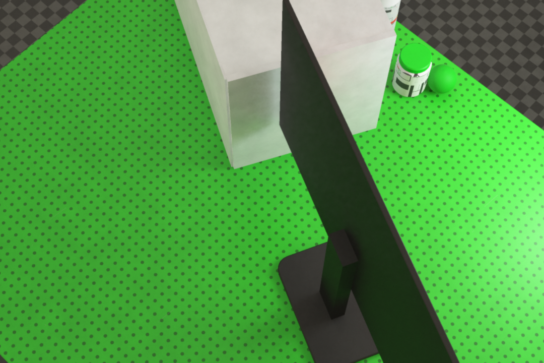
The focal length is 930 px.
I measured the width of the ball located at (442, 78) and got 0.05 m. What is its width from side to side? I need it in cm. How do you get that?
Real size ≈ 5.0 cm, as given
Answer: 5.0 cm
